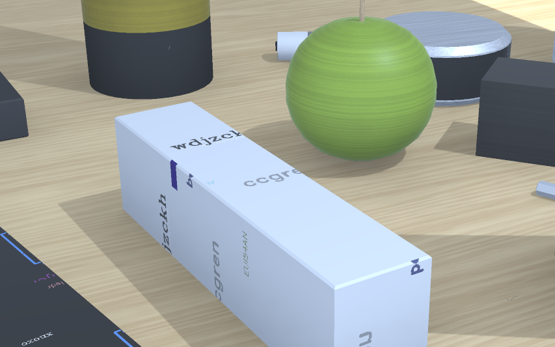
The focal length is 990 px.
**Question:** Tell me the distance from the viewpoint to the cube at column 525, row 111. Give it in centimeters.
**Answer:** 48.3 cm.

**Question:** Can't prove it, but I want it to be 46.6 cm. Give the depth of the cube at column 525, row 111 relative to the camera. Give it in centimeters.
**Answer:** 48.3 cm.

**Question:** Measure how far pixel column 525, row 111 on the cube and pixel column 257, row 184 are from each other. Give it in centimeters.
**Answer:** 17.7 cm.

